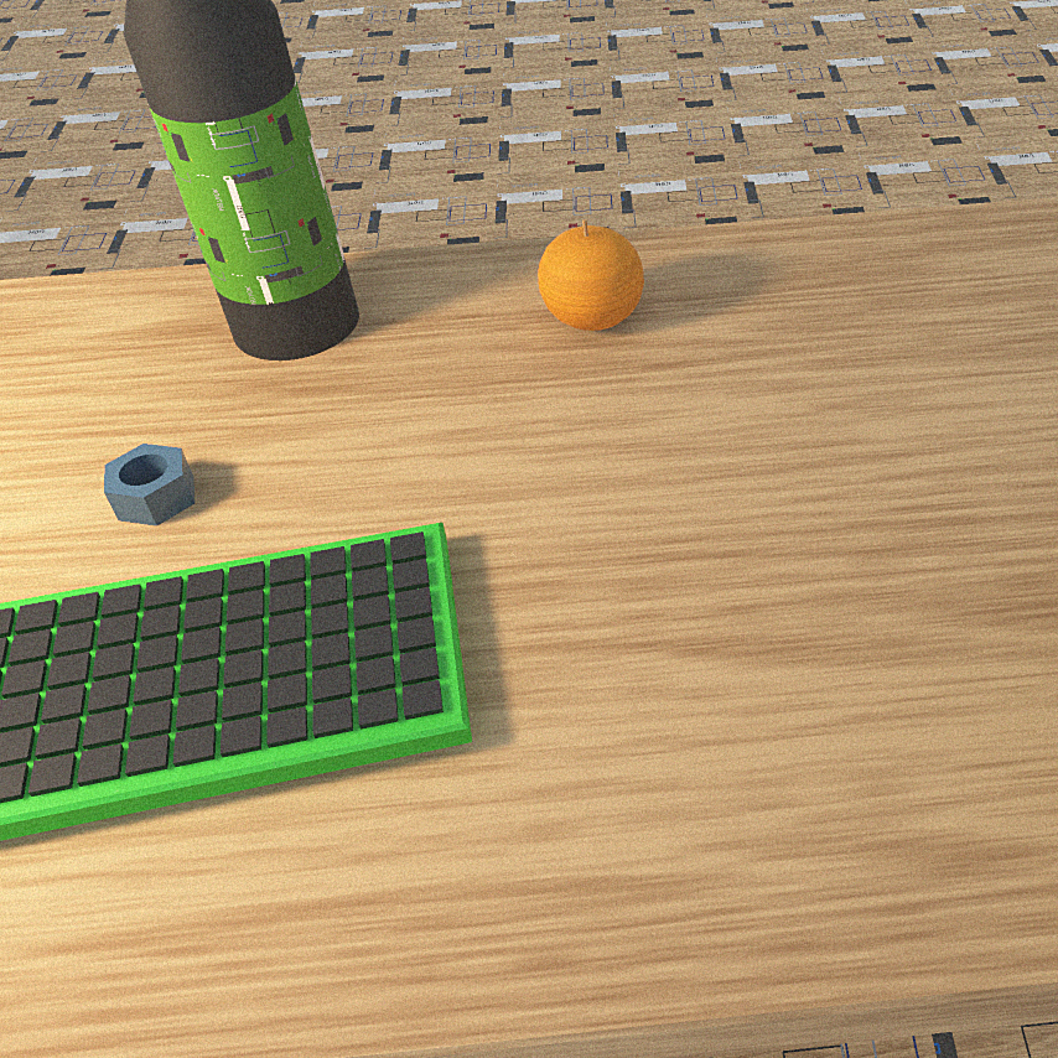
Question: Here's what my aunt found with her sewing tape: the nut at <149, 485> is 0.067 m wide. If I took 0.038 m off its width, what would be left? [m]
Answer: 0.029

